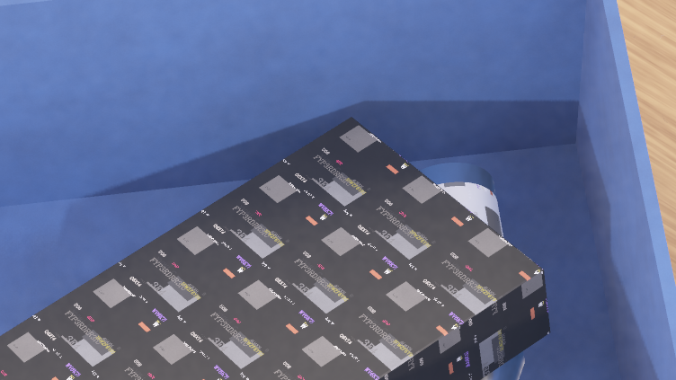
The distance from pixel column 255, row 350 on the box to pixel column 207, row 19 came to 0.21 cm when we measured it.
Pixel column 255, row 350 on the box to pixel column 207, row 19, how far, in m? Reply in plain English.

I think there's been a mix-up: it looks like 0.21 m, not 0.21 cm.

